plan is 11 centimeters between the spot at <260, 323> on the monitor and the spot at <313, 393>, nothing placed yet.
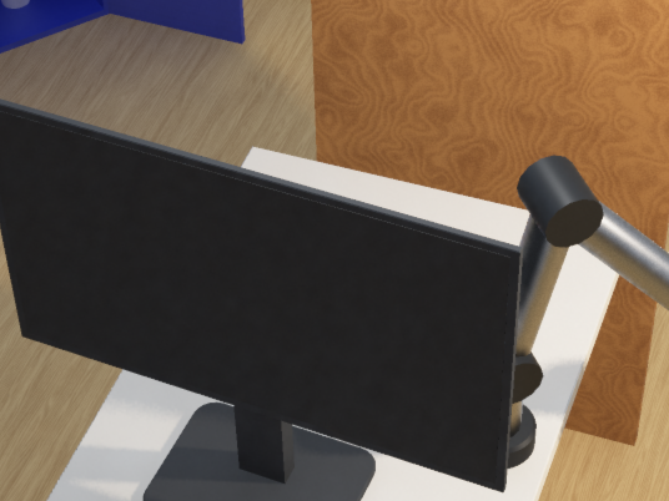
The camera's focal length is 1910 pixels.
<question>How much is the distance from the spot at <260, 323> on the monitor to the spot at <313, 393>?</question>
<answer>10 centimeters</answer>
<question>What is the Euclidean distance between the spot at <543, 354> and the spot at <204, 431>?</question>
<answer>40 centimeters</answer>
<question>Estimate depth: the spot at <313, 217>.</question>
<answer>175 centimeters</answer>
